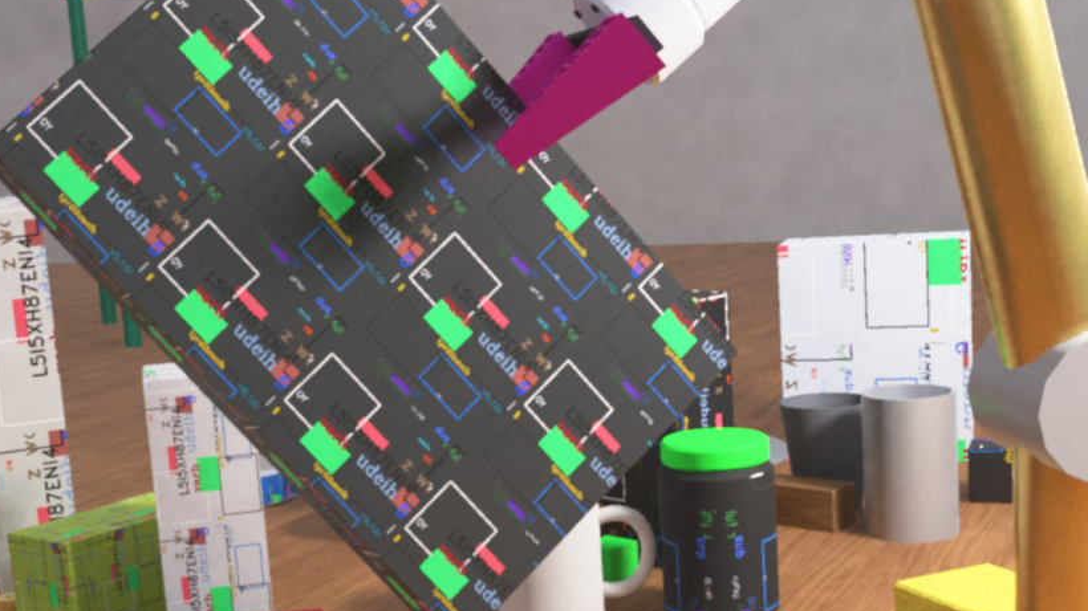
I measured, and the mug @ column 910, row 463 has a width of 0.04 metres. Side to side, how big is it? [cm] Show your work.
True span = 4.0 cm (from the question)
There's nothing to calculate: the width is 4.0 cm.
